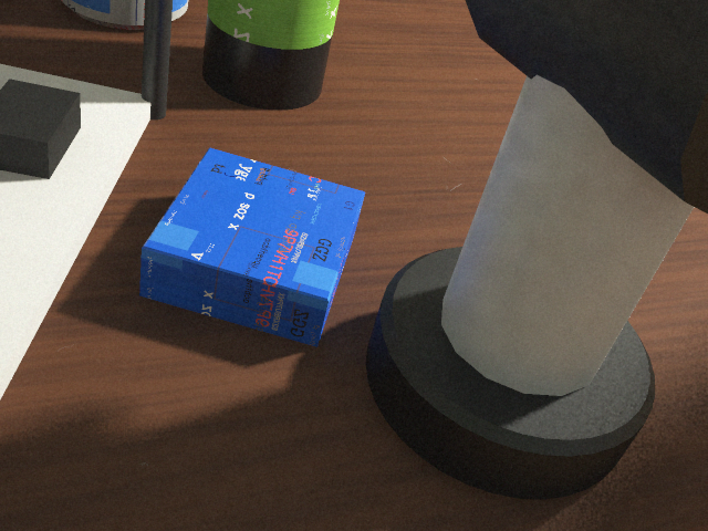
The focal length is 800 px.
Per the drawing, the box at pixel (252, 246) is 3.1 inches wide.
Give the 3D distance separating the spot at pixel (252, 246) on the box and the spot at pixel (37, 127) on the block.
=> 4.7 inches.
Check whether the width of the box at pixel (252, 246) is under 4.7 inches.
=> Yep.
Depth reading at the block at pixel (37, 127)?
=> 14.4 inches.
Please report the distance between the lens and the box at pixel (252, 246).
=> 13.3 inches.
